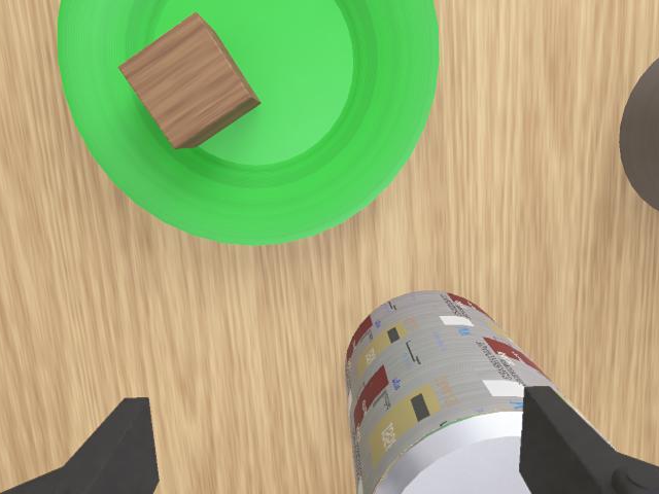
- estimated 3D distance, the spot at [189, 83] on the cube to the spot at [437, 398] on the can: 0.13 m
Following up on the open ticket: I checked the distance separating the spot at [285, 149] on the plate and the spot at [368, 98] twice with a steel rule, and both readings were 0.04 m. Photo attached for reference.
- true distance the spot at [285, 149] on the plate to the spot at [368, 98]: 0.04 m
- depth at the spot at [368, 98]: 0.21 m
